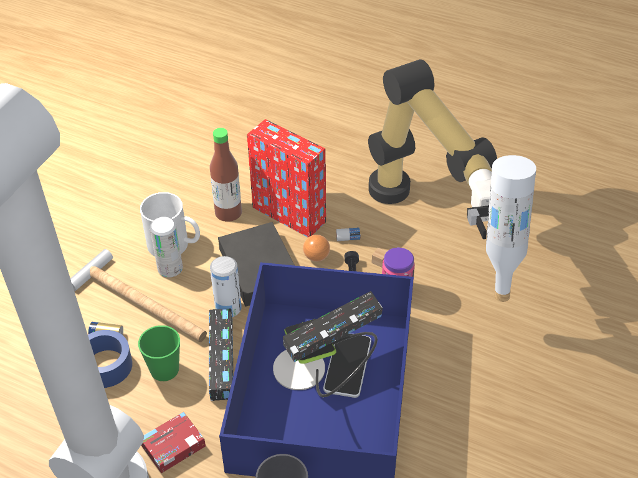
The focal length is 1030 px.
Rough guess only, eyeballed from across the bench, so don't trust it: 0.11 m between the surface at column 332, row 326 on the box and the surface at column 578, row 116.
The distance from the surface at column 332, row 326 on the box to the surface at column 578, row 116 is 0.96 m.
